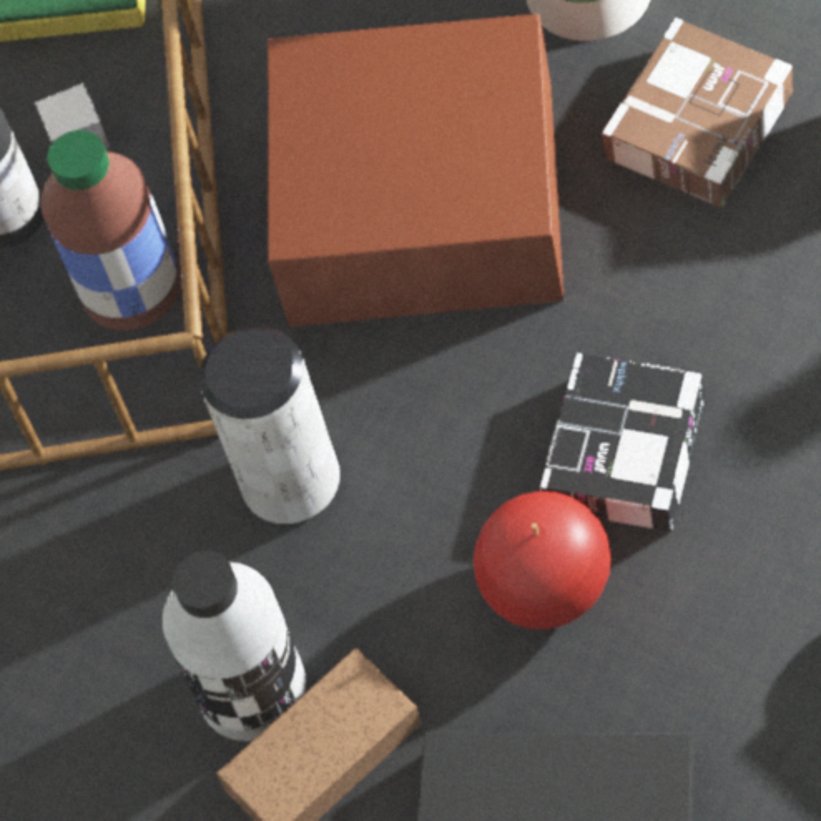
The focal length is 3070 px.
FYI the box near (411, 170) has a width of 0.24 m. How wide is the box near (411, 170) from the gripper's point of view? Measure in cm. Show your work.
Physical size = 24.0 cm (from the question)
So the width is 24.0 cm.
